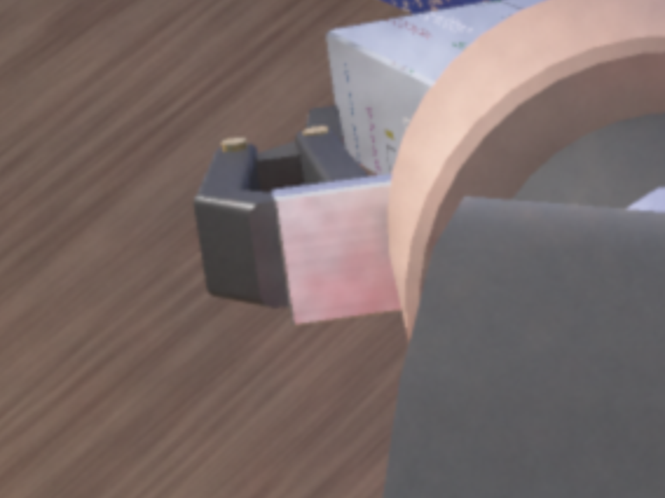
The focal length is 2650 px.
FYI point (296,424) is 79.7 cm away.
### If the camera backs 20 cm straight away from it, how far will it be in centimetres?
99.7 cm

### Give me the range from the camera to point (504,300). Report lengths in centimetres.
30.9 cm

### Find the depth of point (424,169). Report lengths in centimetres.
48.8 cm

